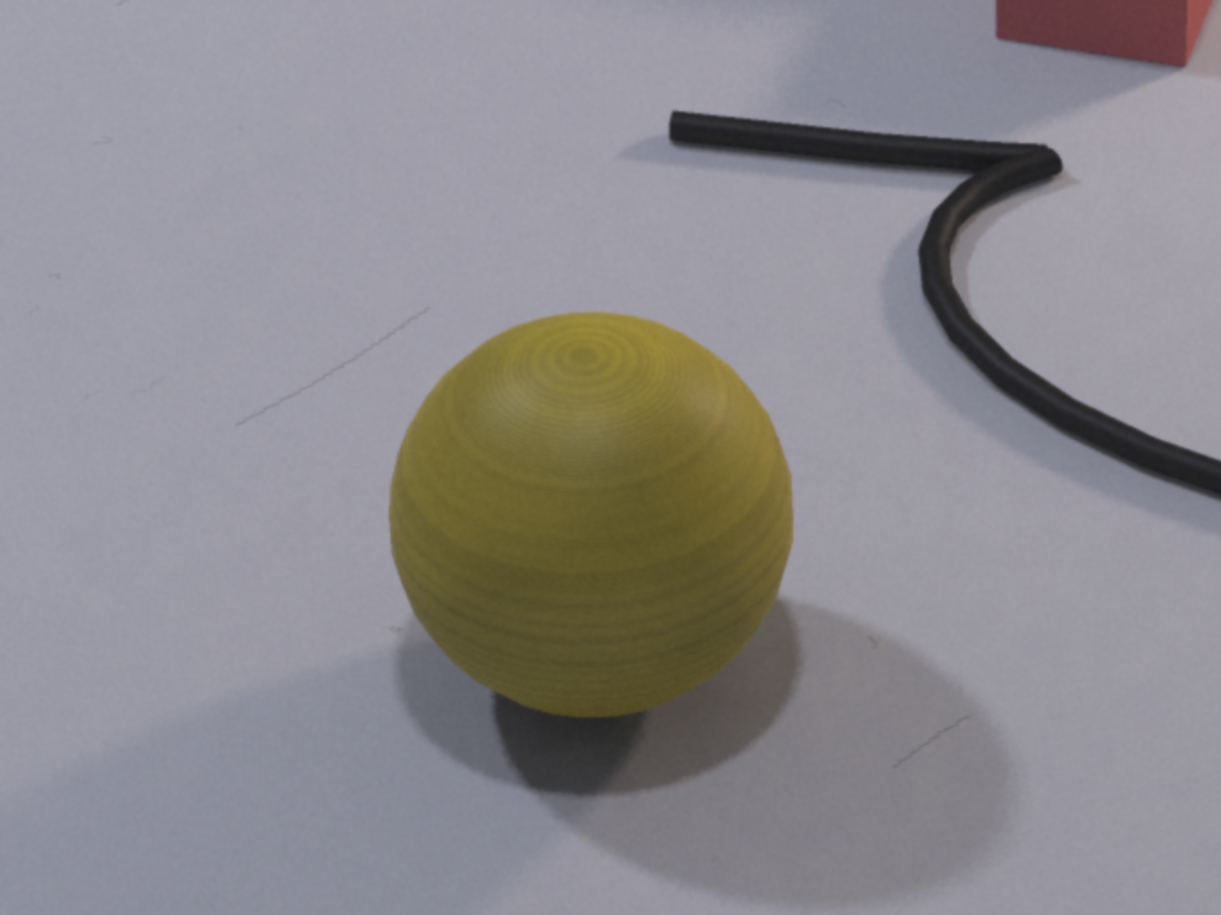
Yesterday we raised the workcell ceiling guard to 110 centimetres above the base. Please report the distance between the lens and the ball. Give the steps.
True span ≈ 7.2 cm
Endpoints: (389, 514), (792, 514)
Apparent span = 792 − 389 = 403 px
Focal length ≈ 5860 px
Depth = focal length × true span / apparent span = 5860 × 7.2 / 403 = 104.7 cm
